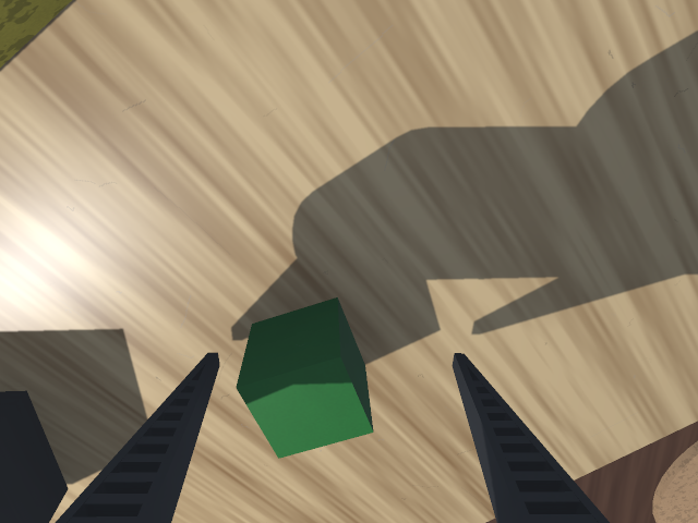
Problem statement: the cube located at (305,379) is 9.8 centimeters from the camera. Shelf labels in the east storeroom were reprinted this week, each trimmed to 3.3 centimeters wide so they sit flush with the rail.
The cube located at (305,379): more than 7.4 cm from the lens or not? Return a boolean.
True
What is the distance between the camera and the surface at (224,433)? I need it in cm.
Around 13.8 cm.
